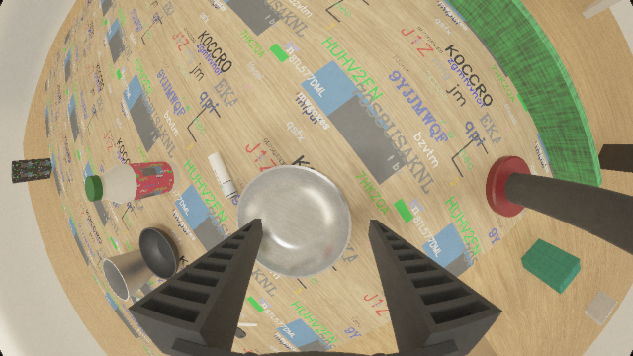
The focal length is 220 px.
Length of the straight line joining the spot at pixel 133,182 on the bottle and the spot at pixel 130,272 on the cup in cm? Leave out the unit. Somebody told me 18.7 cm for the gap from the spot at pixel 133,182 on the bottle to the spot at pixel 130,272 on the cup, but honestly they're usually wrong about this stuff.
19.1
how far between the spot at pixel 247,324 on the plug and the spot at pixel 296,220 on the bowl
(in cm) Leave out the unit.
22.3
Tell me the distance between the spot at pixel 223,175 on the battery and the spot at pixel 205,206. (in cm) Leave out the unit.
6.9
